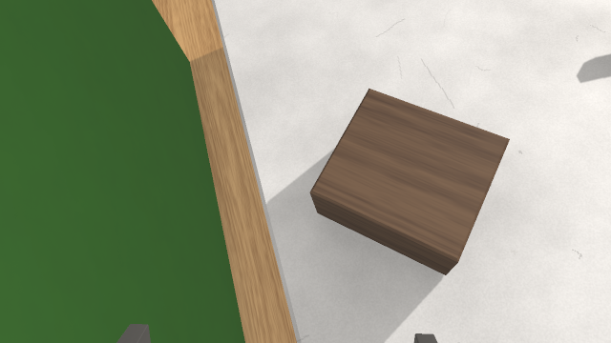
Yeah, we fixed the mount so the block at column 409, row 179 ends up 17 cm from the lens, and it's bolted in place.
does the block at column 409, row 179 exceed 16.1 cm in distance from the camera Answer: Yep.
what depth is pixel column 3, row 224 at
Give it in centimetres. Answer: 42.2 cm.
